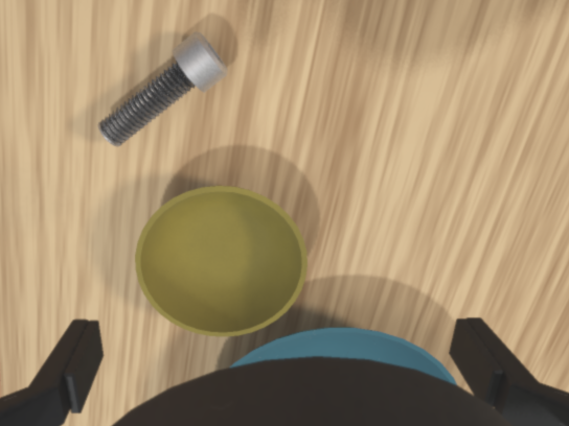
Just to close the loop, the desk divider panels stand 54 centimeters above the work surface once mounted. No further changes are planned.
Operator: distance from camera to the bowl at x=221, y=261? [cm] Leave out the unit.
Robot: 26.9
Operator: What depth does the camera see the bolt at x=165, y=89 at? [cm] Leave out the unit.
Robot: 21.2
